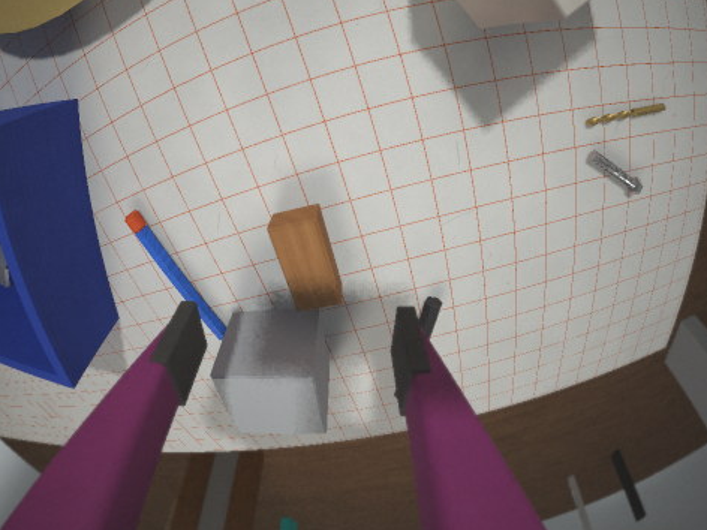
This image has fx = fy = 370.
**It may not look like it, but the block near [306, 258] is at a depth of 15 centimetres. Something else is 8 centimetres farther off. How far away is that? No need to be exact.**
23 centimetres

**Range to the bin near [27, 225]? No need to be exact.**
10 centimetres

